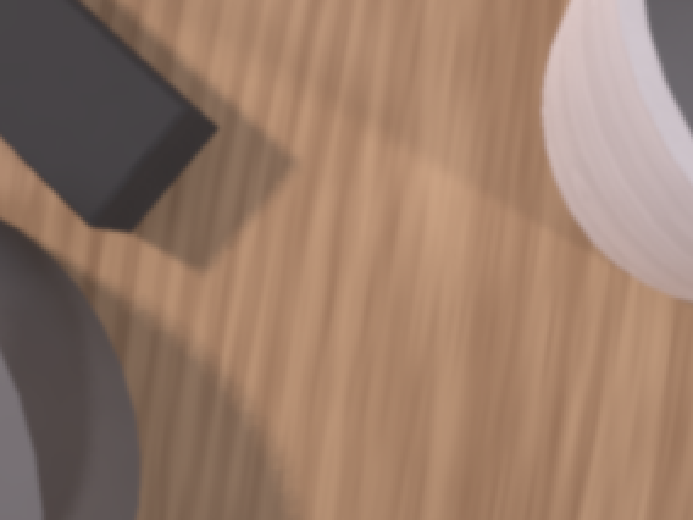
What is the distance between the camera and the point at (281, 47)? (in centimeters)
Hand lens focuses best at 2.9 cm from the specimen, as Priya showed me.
about 18.5cm

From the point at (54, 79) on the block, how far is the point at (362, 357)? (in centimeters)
about 7.9cm

